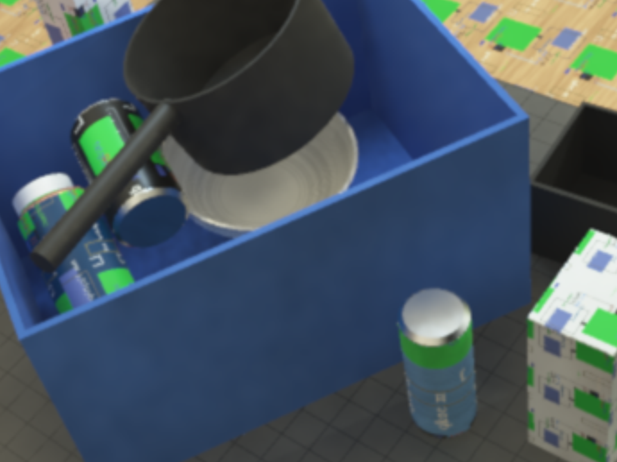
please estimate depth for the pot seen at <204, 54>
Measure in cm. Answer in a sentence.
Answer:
Relative to the camera, the pot seen at <204, 54> sits at a depth of 107.3 cm.
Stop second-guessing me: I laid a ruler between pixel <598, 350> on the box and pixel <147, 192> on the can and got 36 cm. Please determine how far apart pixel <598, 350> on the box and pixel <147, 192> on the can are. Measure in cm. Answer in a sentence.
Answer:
A string stretched from pixel <598, 350> on the box to pixel <147, 192> on the can would measure 36 cm.
